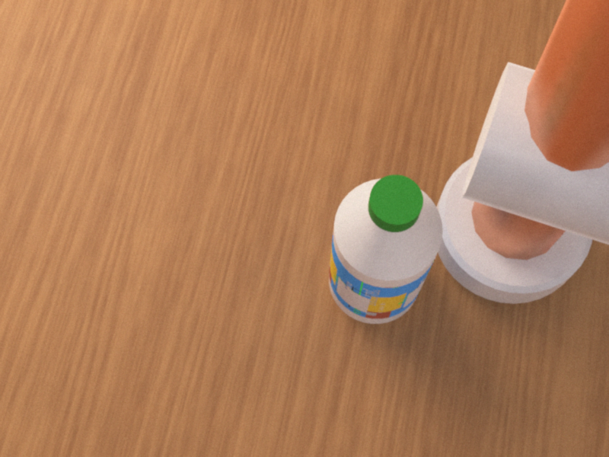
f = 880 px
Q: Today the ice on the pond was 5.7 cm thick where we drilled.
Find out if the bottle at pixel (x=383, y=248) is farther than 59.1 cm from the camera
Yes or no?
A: No.
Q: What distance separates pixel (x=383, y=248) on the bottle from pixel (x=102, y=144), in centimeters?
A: Just about 27 cm.
